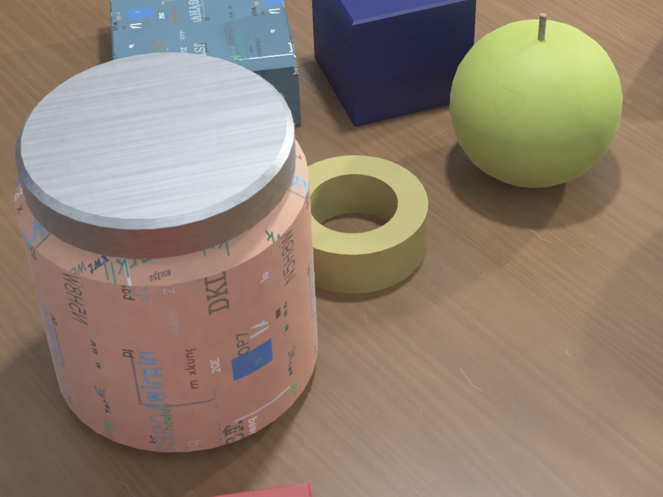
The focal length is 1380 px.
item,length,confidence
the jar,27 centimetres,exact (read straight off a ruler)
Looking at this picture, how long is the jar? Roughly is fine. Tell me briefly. The true length of the jar, not its pixel size, is 27 centimetres.
